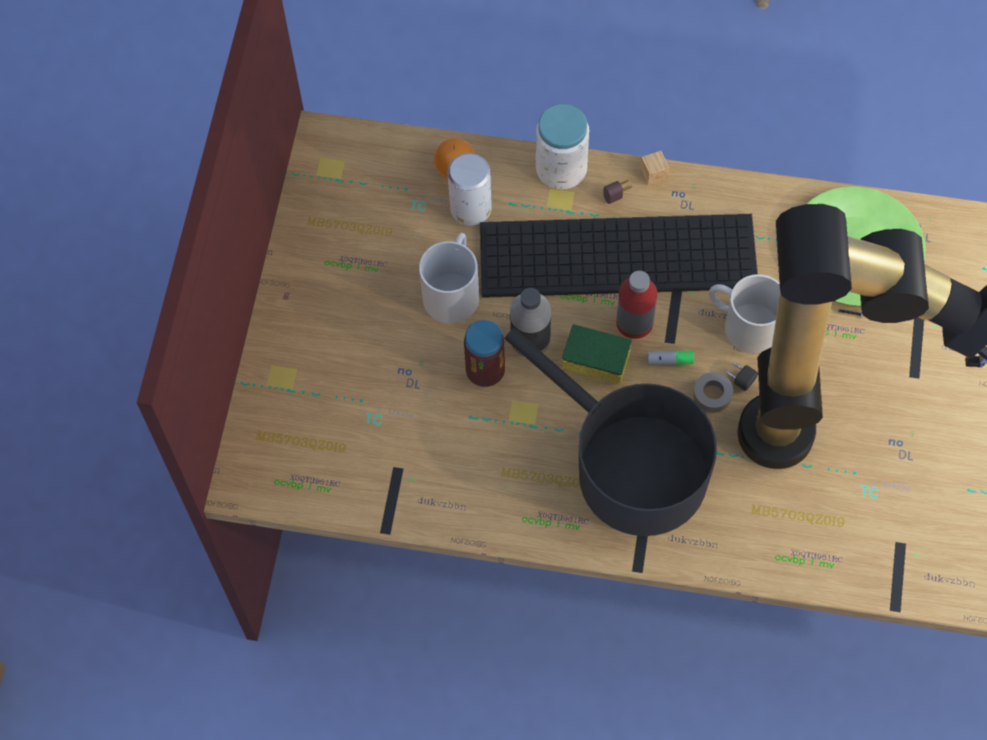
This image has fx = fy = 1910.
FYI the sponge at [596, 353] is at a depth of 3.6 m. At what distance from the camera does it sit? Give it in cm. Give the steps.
Depth ~ 360.0 cm (as stated)
No estimate is needed, so the answer is 360.0 cm.
